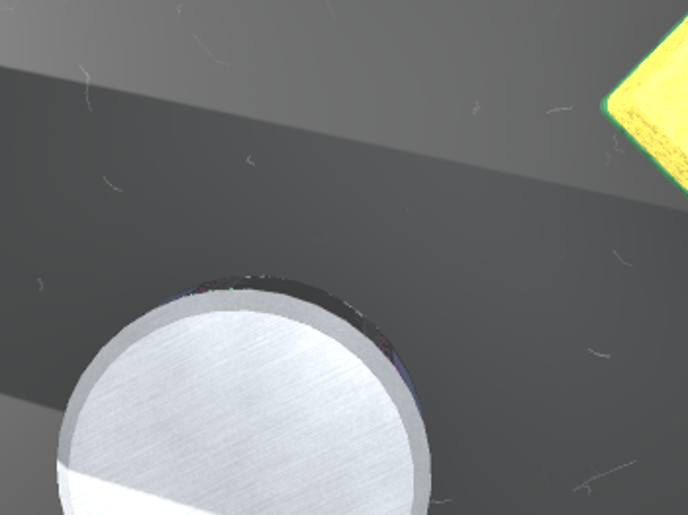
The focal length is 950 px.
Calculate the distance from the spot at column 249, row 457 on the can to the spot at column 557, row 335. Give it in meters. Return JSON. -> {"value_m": 0.084}
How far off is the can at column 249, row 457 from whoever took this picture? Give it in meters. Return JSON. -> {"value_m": 0.207}
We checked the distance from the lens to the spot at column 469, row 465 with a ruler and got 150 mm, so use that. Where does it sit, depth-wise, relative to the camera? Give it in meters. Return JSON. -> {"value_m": 0.15}
